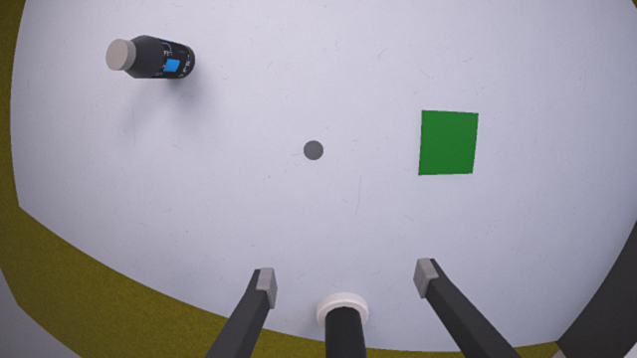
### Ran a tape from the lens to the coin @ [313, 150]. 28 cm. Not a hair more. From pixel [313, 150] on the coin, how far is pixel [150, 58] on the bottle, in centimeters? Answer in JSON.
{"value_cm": 18}

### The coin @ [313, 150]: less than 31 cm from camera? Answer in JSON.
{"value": true}

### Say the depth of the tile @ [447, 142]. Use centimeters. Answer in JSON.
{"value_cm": 27}

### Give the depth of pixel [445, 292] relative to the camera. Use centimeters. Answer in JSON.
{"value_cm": 9}

